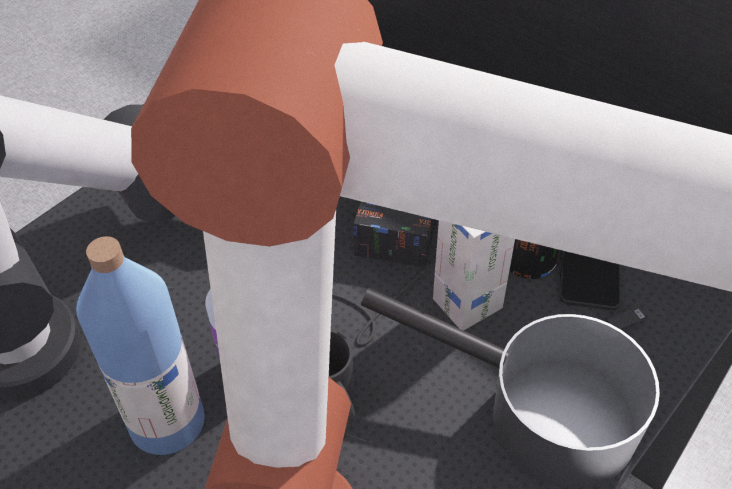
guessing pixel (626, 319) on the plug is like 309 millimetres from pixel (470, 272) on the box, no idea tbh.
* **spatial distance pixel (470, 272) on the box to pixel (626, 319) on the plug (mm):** 230
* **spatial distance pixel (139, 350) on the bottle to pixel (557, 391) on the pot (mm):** 492
